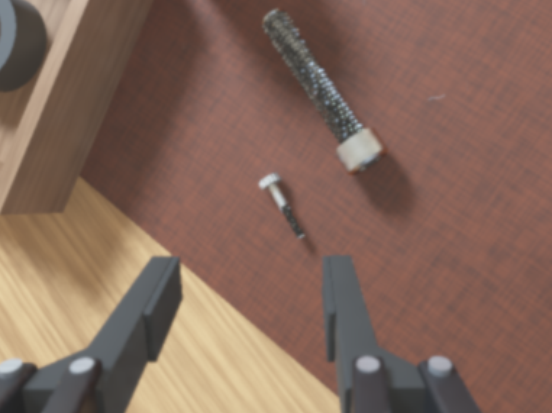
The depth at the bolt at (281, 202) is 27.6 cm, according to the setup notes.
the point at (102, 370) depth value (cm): 15
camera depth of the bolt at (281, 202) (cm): 27.6
